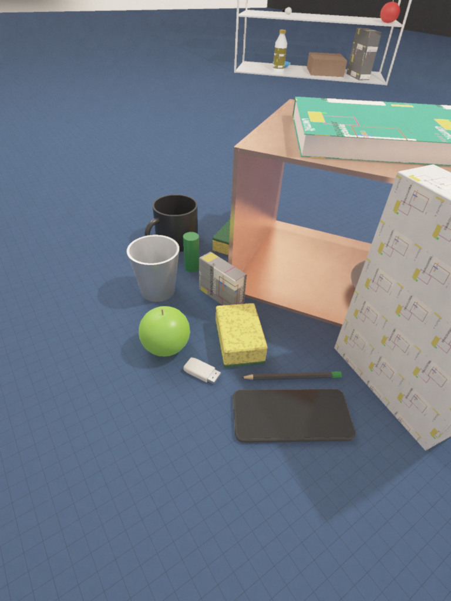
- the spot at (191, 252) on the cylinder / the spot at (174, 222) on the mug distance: 7.6 cm
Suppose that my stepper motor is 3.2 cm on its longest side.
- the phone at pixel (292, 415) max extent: 14.9 cm
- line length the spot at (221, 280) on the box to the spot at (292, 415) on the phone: 23.6 cm
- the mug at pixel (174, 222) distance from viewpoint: 69.4 cm
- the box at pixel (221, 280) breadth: 9.1 cm
